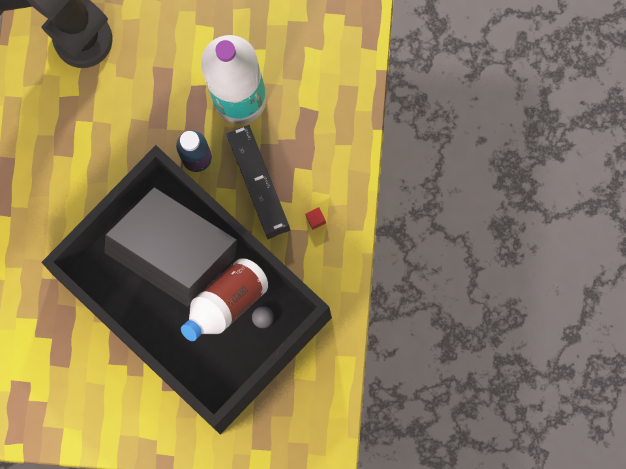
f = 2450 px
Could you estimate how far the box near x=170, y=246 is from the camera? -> 12.5 feet
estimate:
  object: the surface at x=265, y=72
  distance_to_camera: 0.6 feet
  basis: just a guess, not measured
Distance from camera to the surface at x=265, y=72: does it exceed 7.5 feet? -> yes
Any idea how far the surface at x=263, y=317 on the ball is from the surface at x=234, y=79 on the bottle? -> 1.3 feet
